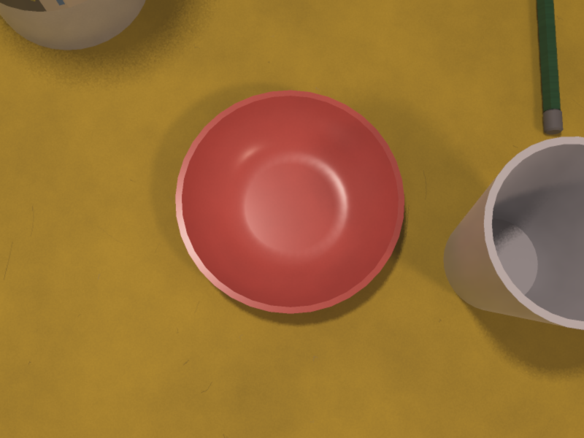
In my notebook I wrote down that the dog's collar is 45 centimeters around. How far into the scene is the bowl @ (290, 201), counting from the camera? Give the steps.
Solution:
Real size ≈ 11.1 cm
Opposite edges: (176, 202), (404, 202)
Size in the image = 404 - 176 = 228 px
Focal length ≈ 610 px
Depth = focal length × real size / size in the image = 610 × 11.1 / 228 = 29.7 cm
